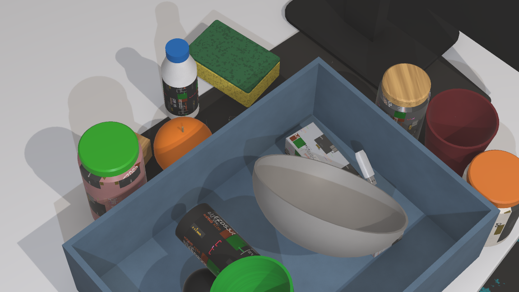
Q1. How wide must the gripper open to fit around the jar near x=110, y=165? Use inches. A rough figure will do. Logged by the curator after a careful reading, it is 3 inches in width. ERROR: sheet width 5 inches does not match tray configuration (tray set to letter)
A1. 3

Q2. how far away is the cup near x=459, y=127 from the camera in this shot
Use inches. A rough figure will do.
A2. 52

